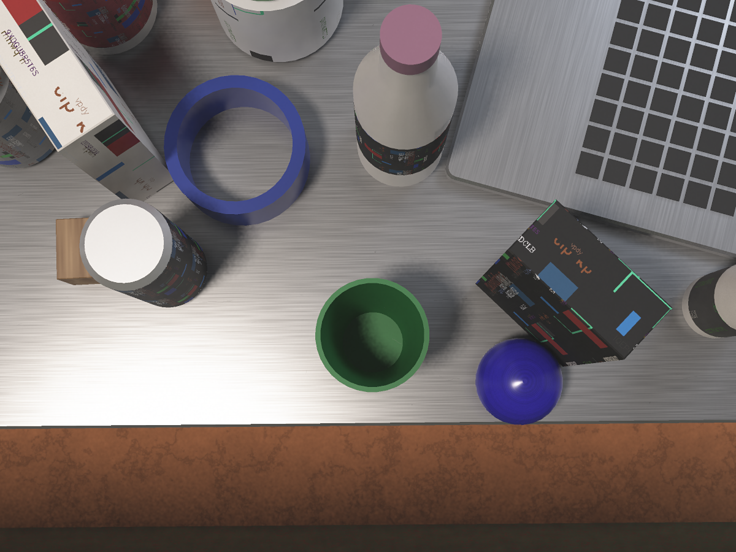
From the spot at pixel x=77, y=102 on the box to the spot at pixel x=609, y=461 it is 117 centimetres.
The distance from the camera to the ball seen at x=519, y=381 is 66.3 centimetres.
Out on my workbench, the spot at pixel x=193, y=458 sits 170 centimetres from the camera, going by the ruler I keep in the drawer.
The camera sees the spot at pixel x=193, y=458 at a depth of 170 centimetres.
